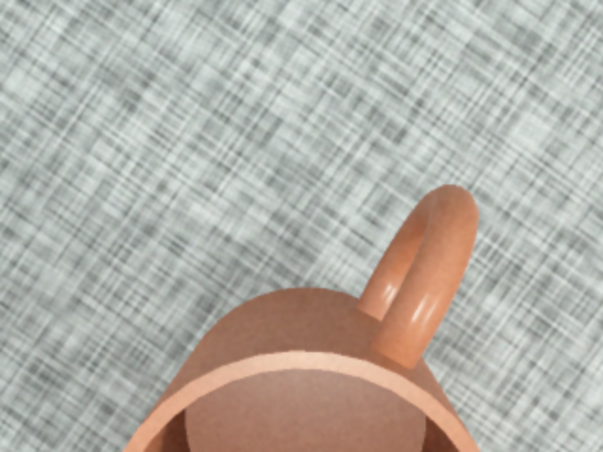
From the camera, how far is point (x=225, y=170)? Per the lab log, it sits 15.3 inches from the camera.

It's 15.3 inches away.

